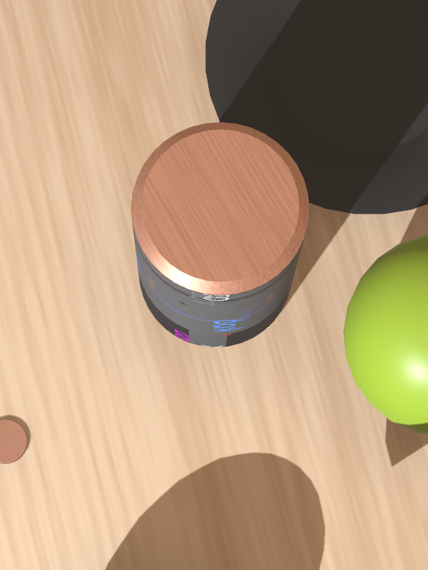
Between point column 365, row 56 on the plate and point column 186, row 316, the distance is 162 mm.
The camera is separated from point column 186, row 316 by 728 mm.
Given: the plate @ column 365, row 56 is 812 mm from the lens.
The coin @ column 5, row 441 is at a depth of 777 mm.
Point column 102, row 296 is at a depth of 792 mm.
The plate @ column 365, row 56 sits 812 mm from the camera.
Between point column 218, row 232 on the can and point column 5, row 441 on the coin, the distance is 162 mm.
